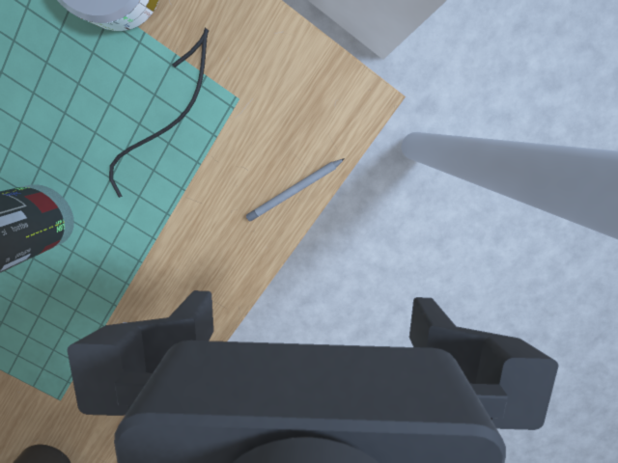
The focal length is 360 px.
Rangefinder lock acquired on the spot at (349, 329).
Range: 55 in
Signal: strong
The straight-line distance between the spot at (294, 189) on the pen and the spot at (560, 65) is 47.3 in.
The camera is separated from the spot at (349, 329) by 55 in.
